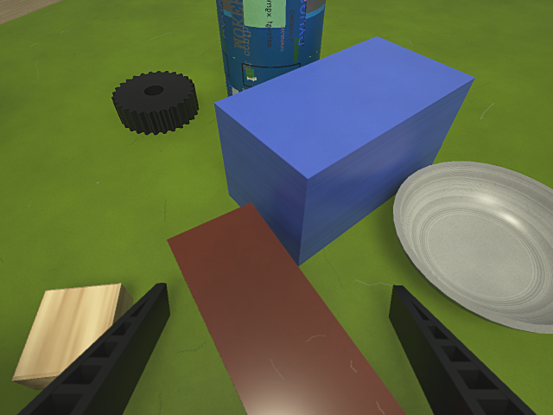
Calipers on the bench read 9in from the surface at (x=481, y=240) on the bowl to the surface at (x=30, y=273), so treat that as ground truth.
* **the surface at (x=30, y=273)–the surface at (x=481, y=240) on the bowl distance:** 9in.
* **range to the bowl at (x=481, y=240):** 7in.
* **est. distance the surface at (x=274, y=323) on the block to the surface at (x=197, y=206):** 4in.
